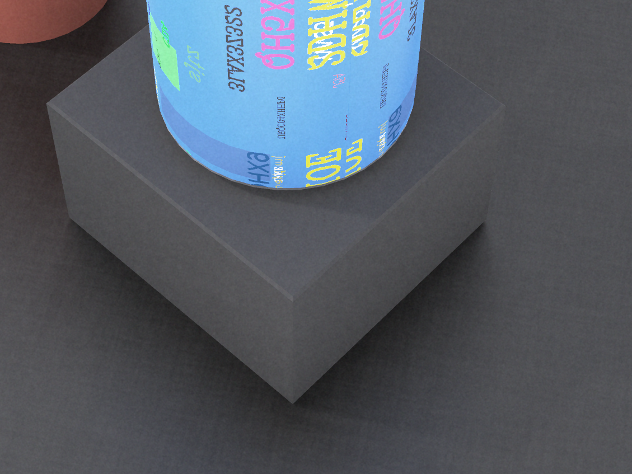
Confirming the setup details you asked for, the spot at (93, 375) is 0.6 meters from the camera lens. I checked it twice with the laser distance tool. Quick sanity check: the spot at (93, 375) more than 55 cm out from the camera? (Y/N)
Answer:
Y
